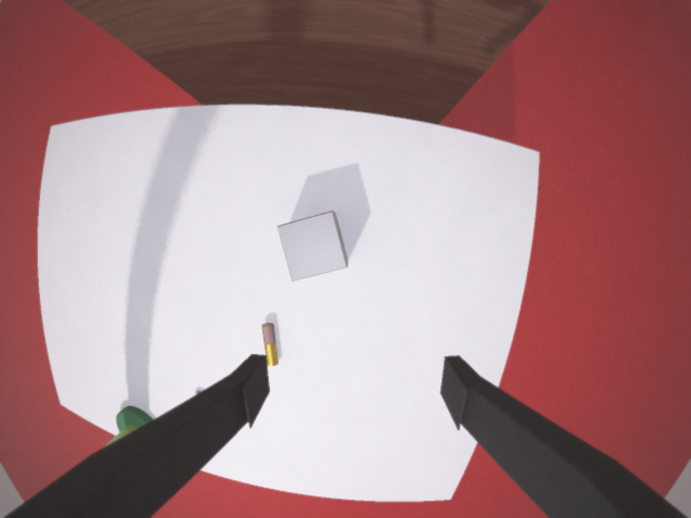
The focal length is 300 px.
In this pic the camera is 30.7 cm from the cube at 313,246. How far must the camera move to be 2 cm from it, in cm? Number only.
28.7
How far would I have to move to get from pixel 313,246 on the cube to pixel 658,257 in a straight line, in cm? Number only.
210.8
